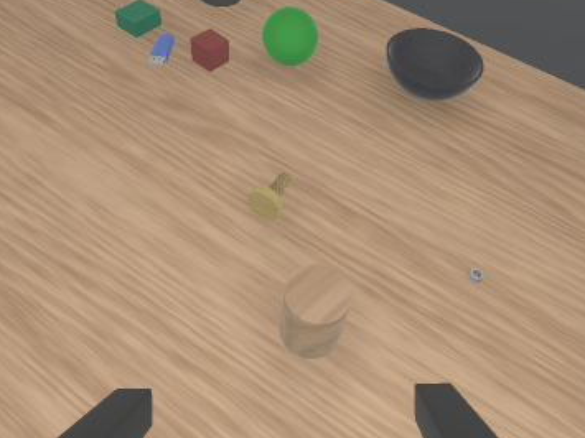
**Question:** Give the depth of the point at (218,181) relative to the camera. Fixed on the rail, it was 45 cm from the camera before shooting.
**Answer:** 45 cm

